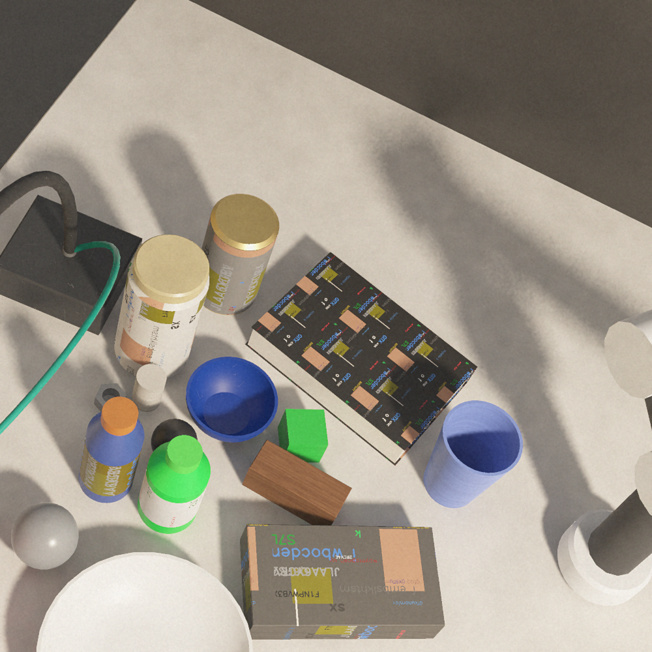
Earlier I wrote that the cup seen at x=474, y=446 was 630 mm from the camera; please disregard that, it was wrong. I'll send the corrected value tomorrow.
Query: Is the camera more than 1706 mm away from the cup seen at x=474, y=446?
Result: no
